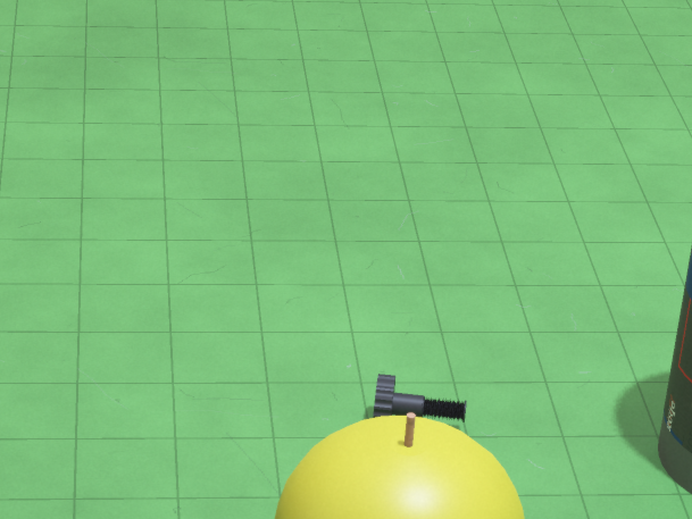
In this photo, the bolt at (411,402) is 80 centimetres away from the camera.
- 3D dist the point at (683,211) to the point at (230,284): 22 centimetres
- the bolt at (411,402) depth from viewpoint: 80 centimetres
